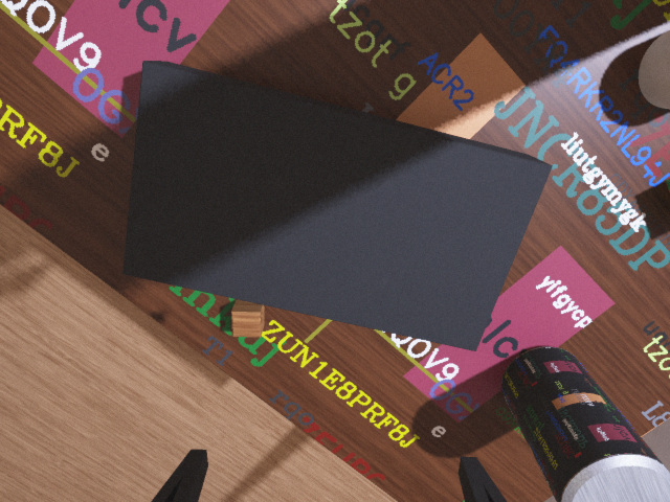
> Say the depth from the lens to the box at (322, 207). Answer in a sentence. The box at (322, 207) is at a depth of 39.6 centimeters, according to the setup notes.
It's 39.6 centimeters.
